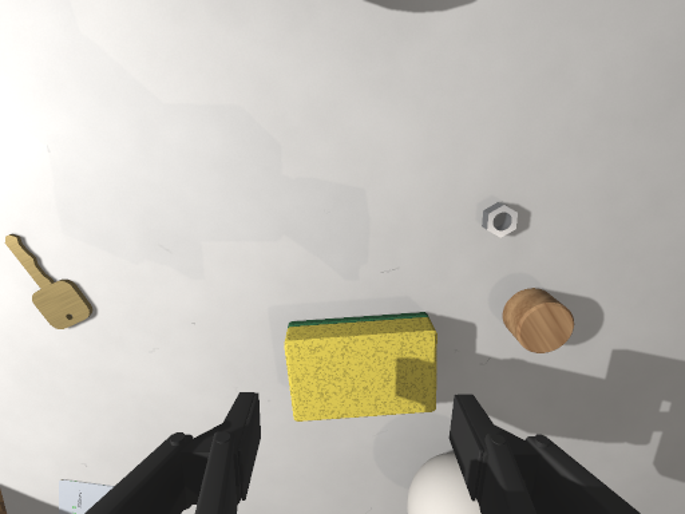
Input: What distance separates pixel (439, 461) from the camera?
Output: 25.3 centimeters.
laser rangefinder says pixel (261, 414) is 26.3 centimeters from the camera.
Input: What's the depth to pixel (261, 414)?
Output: 26.3 centimeters.
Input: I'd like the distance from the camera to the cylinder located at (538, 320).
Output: 22 centimeters.
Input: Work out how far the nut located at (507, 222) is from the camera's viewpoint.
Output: 22 centimeters.
